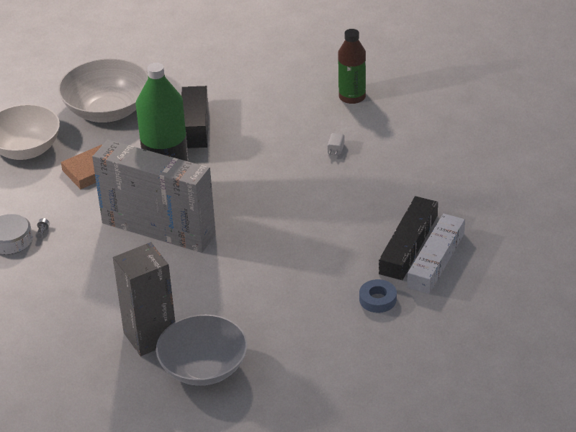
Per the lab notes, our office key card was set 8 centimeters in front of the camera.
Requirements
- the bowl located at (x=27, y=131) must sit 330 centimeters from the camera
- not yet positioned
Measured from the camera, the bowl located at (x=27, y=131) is 320 centimeters away.
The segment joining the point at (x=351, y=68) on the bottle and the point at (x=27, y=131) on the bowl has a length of 68 centimeters.
